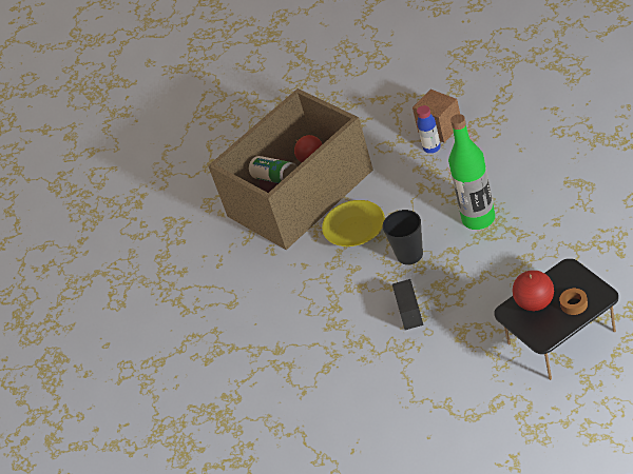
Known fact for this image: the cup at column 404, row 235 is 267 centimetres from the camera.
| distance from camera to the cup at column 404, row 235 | 267 centimetres |
